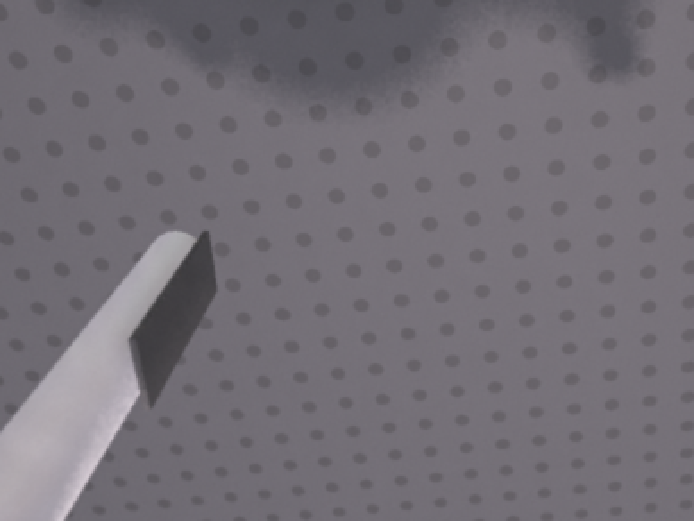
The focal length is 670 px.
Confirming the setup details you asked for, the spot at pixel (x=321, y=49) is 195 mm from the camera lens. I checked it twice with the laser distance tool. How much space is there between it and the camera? 195 mm.
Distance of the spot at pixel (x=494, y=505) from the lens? Approximately 281 mm.
